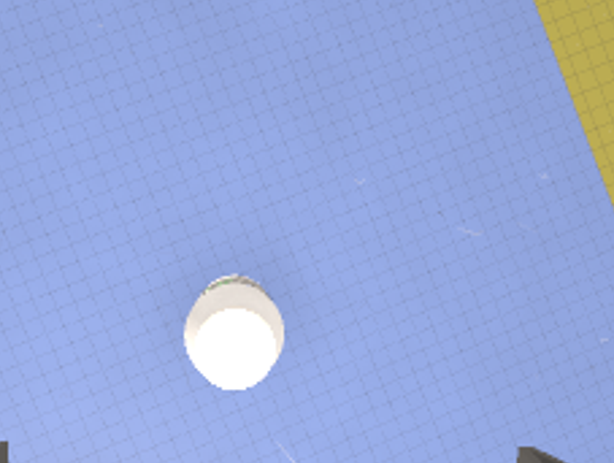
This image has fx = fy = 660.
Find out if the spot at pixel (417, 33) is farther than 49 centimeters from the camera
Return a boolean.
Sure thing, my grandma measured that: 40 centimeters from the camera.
False
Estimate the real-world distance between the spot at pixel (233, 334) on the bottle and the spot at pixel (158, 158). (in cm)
16.6
